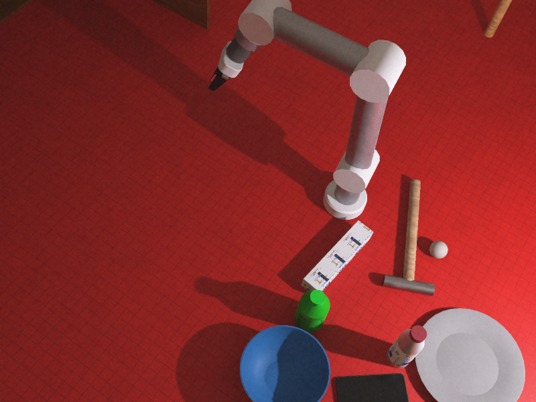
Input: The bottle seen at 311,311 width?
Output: 6 centimetres
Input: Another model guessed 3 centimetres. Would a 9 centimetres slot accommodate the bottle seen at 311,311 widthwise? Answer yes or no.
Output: yes
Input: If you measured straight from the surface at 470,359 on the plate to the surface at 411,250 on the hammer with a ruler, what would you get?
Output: 26 centimetres
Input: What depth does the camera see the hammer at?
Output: 141 centimetres
